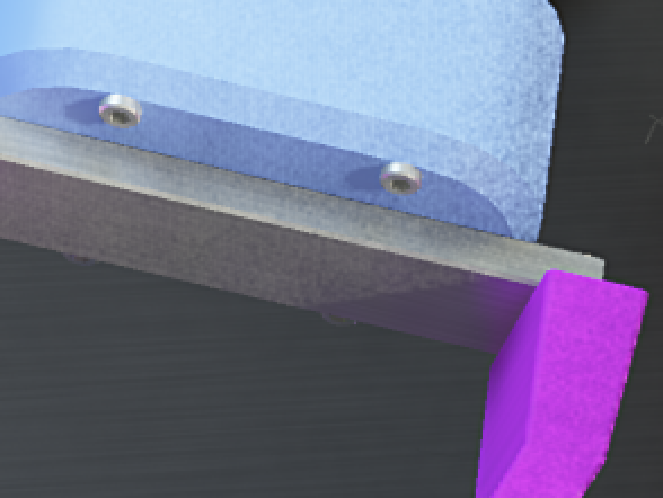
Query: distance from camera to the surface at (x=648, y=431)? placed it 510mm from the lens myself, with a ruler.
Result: The depth of the surface at (x=648, y=431) is 510mm.
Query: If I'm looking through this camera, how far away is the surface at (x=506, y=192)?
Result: The surface at (x=506, y=192) sits 331mm from the camera.
